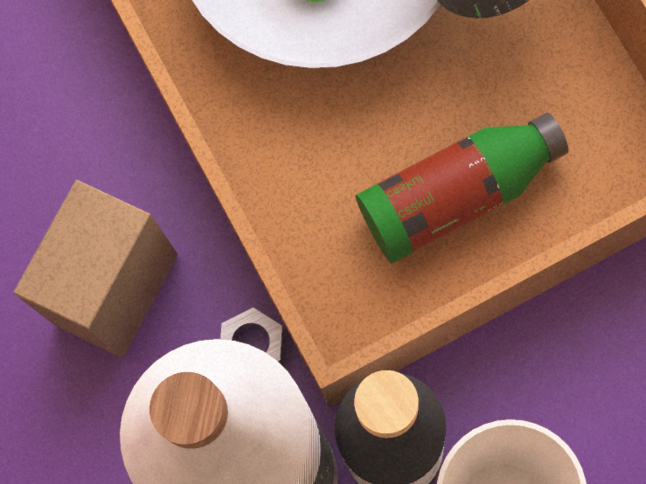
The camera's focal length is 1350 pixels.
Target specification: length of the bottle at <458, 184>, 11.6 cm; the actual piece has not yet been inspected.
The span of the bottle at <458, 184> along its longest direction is 13.8 cm.
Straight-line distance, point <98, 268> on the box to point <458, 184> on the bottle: 22.5 cm.
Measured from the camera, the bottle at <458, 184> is 84.1 cm away.
